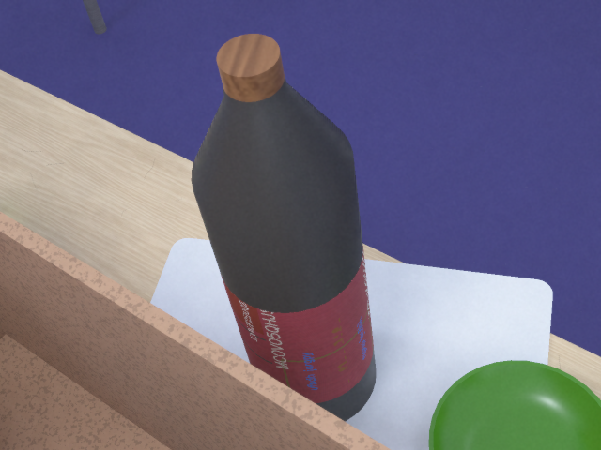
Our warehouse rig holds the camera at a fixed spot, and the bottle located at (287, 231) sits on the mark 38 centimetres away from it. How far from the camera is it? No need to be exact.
The depth is 38 centimetres.

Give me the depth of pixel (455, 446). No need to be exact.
It's 51 centimetres away.

